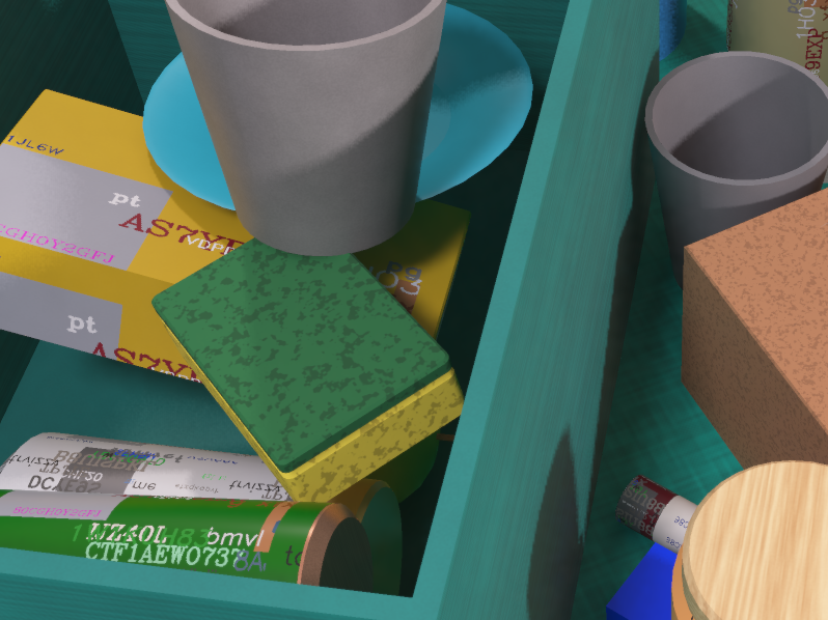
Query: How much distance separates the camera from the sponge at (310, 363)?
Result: Approx. 499 millimetres
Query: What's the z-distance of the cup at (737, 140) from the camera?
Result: Approx. 695 millimetres
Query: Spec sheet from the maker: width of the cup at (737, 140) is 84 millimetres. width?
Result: 84 millimetres
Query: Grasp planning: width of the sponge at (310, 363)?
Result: Approx. 65 millimetres
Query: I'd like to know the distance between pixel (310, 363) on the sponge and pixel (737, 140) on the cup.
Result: Approx. 268 millimetres
